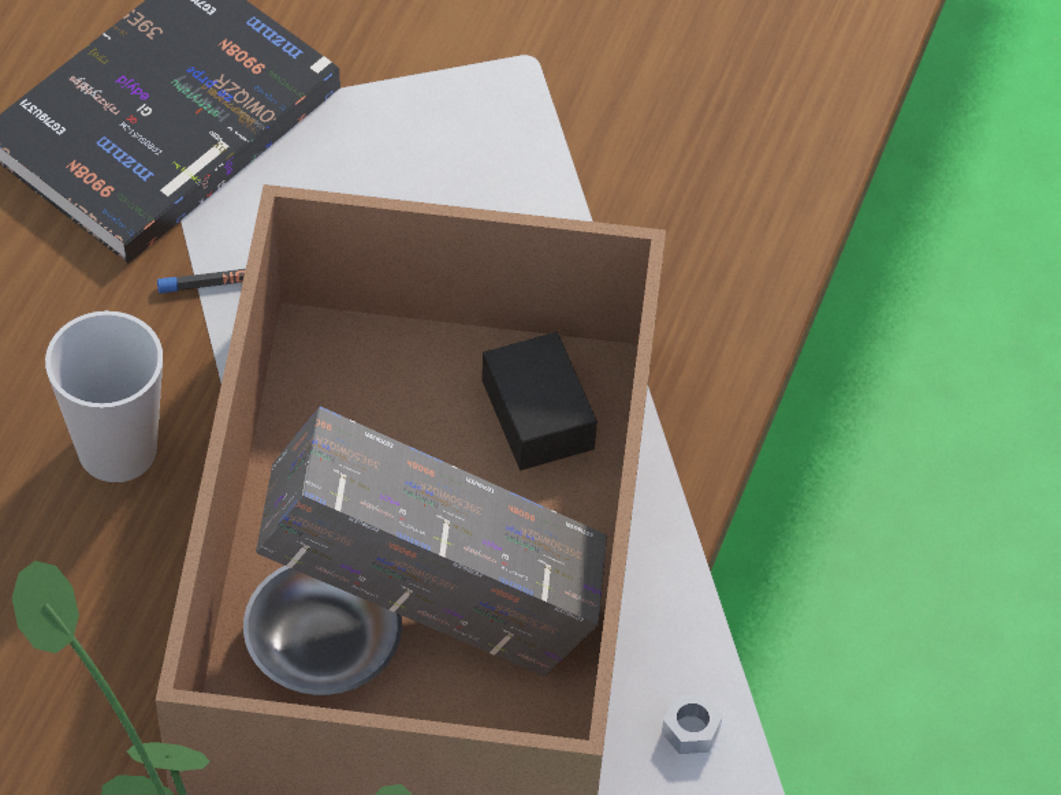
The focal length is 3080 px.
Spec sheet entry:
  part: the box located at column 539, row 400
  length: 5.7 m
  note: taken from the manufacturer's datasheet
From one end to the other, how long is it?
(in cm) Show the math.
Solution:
5.7 m can't be right, so I'll go by the picture.
Distance from the camera ≈ 200.8 cm
Endpoints: (515, 343), (563, 456)
Size in pixels = √((563 - 515)² + (456 - 343)²) = 123 px
Actual size = distance from the camera · size in pixels / focal length = 200.8 · 123 / 3080 = 8.0 cm
